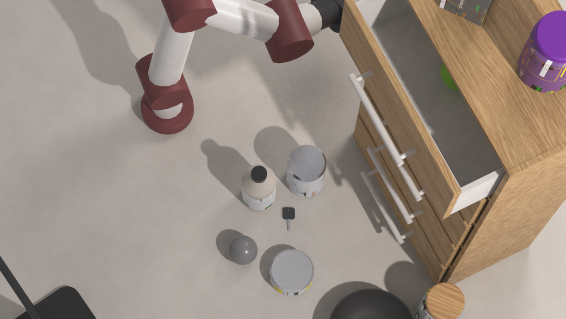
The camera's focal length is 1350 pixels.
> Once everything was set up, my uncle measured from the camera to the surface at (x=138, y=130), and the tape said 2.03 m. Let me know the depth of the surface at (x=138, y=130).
2.03 m
